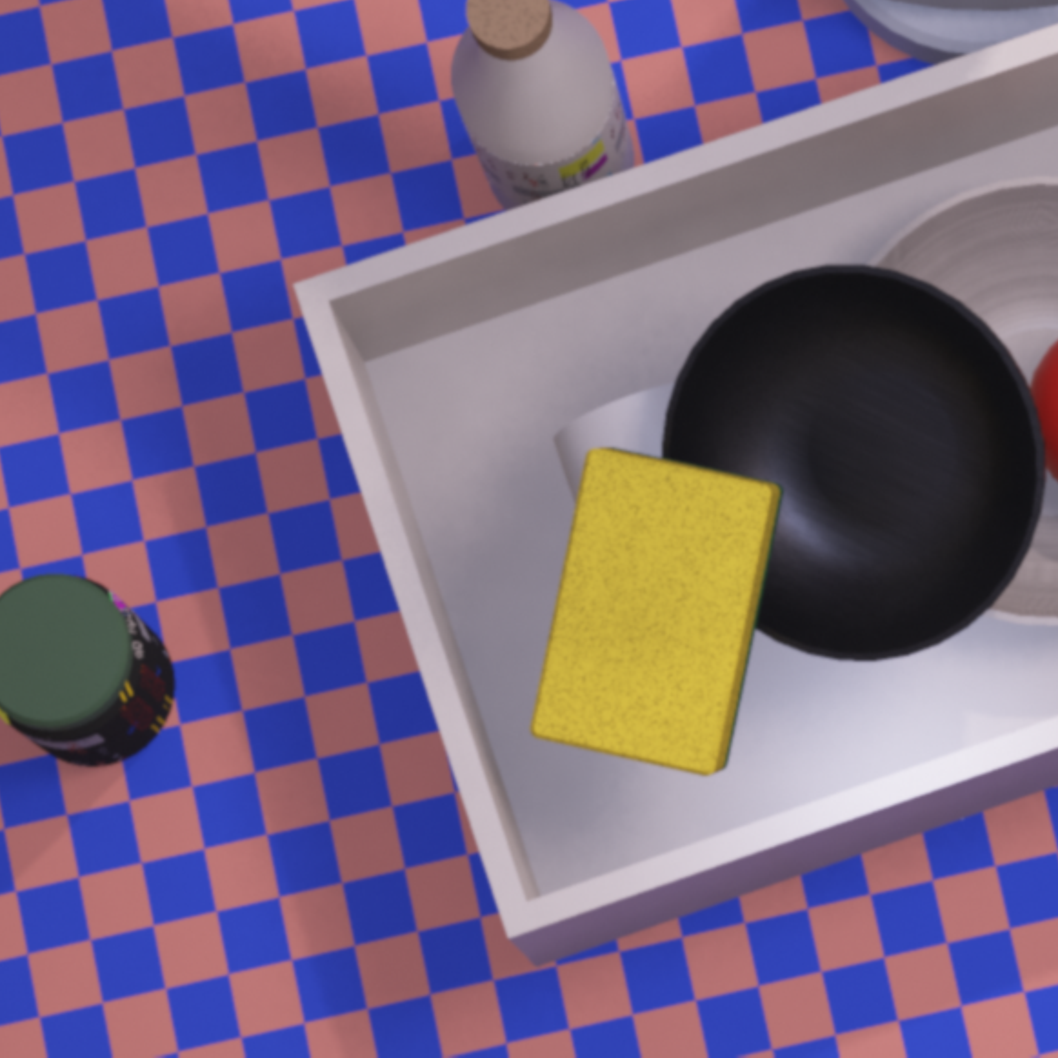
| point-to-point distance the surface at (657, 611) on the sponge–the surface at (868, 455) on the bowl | 0.11 m |
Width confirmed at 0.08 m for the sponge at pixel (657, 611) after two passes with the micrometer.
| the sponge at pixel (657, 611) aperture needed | 0.08 m |
